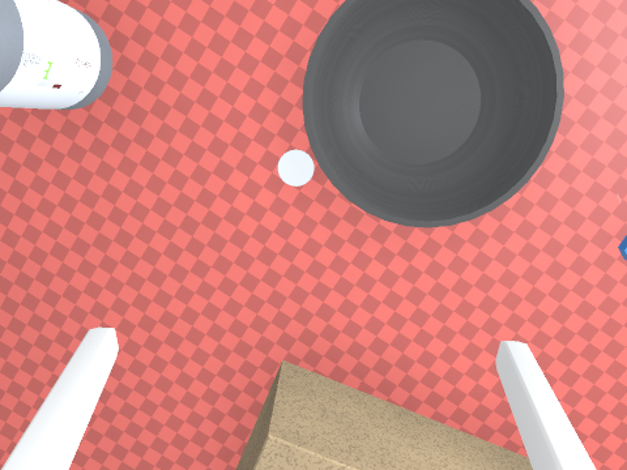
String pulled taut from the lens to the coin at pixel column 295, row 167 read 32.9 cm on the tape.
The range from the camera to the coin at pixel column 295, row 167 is 32.9 cm.
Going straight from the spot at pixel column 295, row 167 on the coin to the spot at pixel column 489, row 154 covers 11 cm.
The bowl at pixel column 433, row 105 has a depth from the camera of 31.8 cm.
